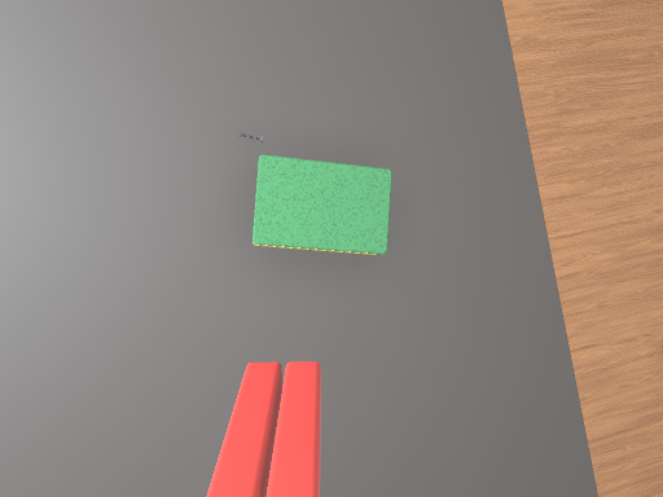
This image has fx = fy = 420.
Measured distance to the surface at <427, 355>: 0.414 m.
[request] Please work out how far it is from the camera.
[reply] 0.414 m
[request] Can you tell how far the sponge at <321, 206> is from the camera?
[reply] 0.364 m
